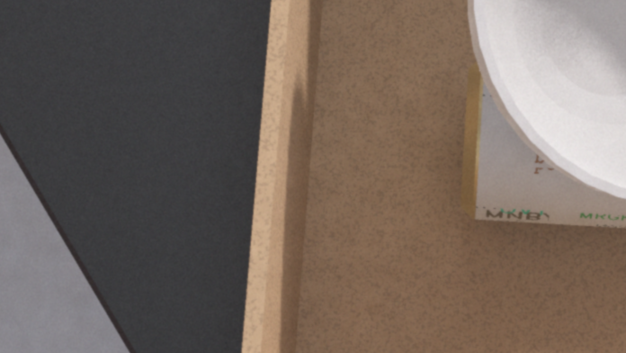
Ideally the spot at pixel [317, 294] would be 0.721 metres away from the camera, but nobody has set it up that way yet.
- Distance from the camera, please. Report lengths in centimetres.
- 65.4 centimetres
